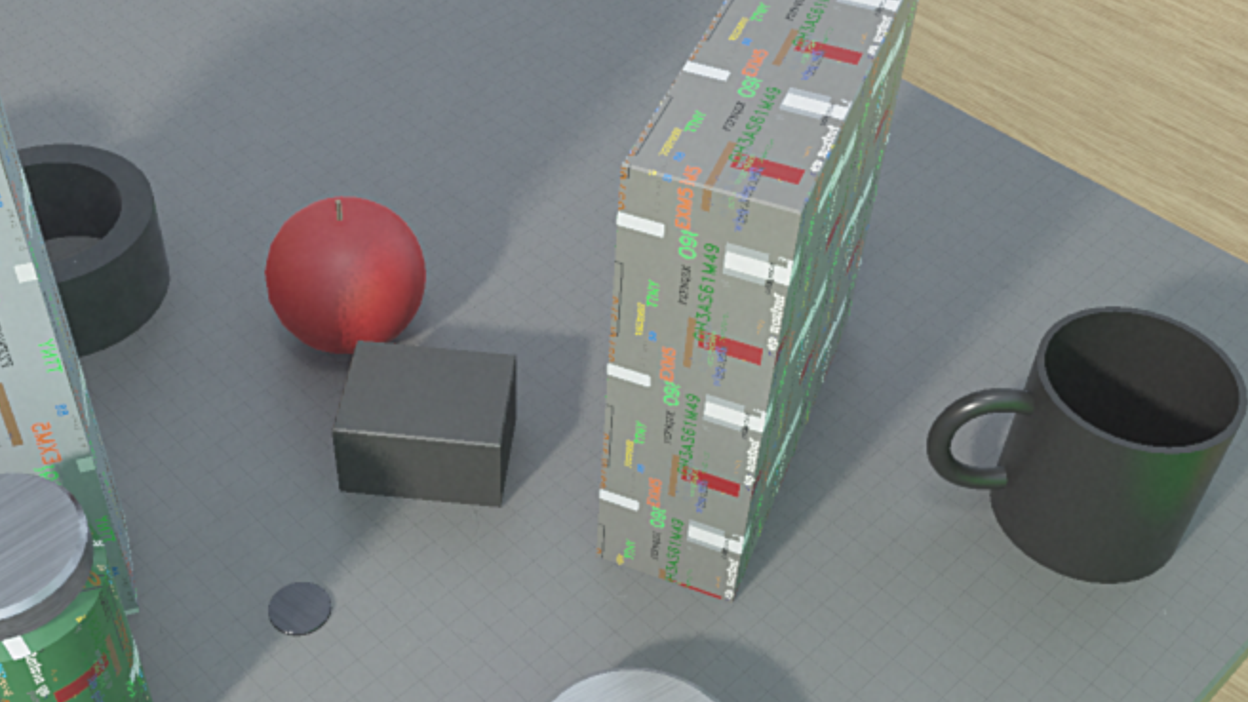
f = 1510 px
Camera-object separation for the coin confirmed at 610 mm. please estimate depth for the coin 610 mm
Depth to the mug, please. 586 mm
